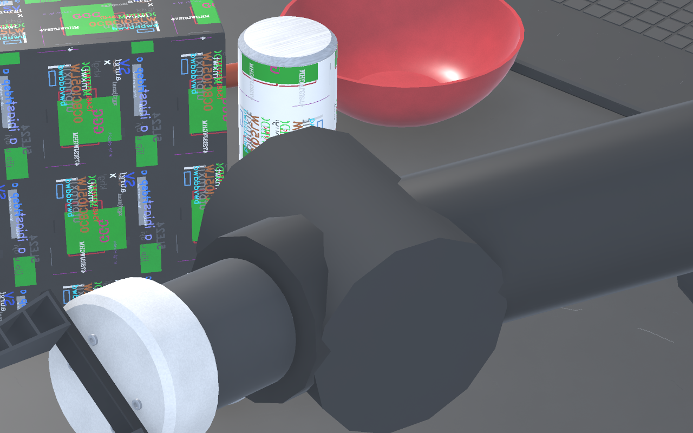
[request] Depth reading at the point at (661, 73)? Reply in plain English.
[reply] The distance between the lens and the point at (661, 73) is 1.613 m.
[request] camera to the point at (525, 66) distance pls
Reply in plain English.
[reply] In camera coordinates, the point at (525, 66) has a depth of 1.624 m.
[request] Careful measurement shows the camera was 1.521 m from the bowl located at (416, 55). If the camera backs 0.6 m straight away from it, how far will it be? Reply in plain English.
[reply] It works out to 2.121 m.
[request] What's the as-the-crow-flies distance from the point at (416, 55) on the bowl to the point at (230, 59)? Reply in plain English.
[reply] Going straight from the point at (416, 55) on the bowl to the point at (230, 59) covers 0.132 m.
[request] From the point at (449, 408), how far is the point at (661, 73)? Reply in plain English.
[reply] The segment joining the point at (449, 408) and the point at (661, 73) has a length of 0.403 m.
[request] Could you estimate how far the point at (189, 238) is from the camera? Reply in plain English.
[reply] The depth of the point at (189, 238) is 1.222 m.
